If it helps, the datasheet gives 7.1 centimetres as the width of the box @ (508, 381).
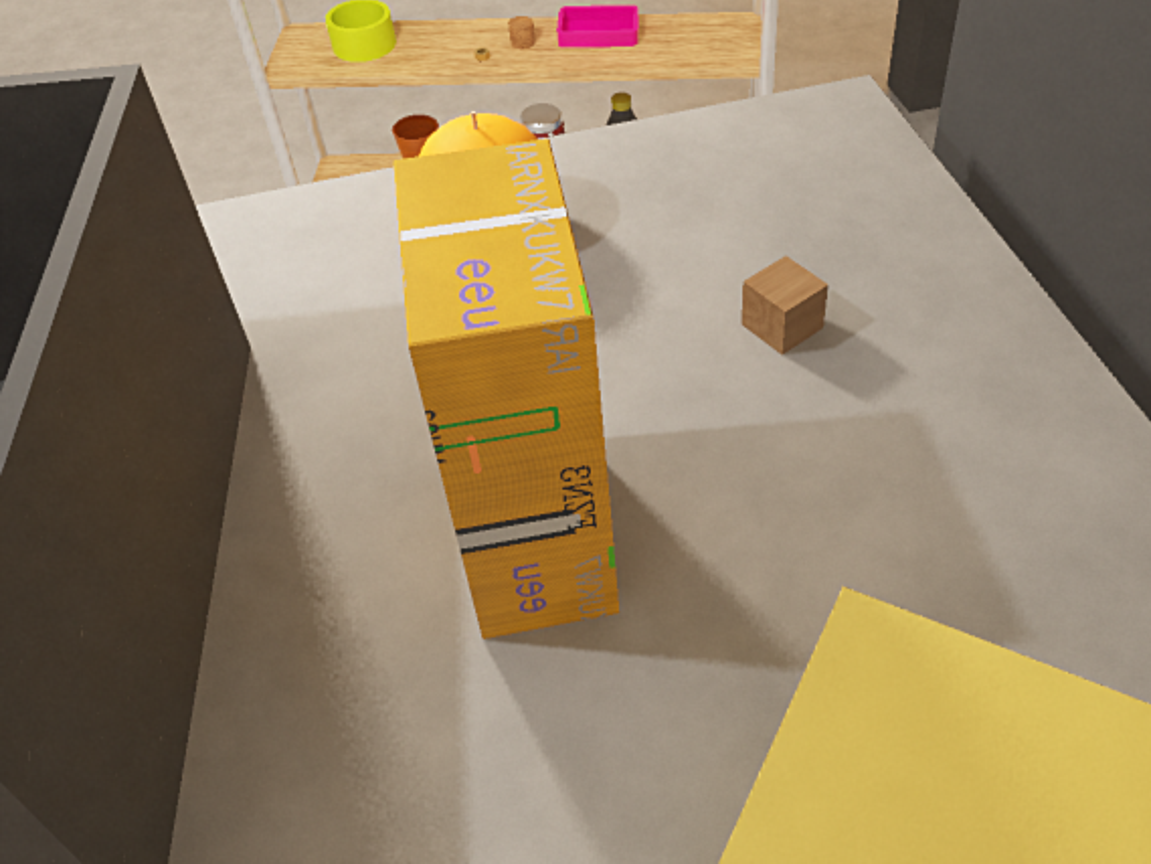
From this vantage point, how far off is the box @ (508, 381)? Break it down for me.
Actual size ≈ 7.1 cm (from the question)
Edges: (423, 401), (597, 377)
Apparent size = √((597 − 423)² + (401 − 377)²) = 176 px
Focal length ≈ 1150 px
Depth = focal length × actual size / apparent size = 1150 × 7.1 / 176 = 46.4 cm
